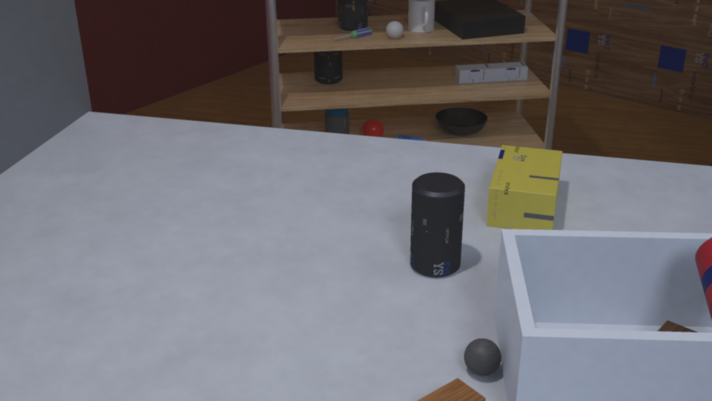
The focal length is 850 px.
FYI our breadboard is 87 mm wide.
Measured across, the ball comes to 38 mm.
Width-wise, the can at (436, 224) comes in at 64 mm.
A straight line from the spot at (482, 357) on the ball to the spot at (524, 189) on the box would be 348 mm long.
